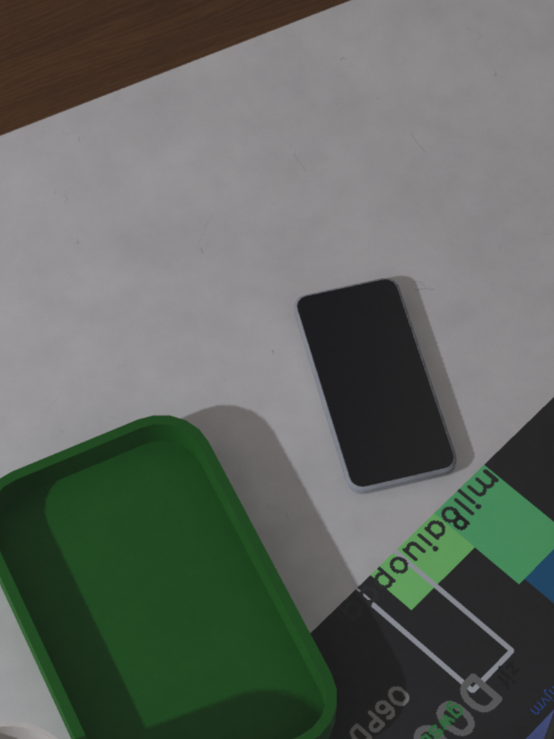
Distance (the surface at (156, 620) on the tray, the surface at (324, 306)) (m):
0.25
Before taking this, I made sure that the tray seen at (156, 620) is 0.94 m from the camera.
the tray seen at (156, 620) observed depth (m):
0.94
